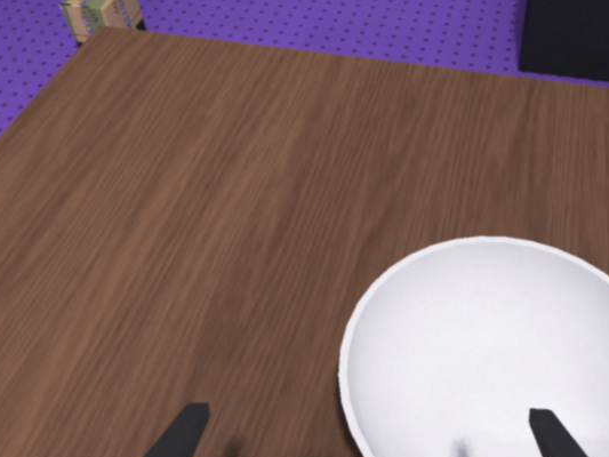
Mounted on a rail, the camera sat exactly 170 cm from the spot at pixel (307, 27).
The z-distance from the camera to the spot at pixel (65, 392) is 25 cm.
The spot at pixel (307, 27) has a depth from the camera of 170 cm.
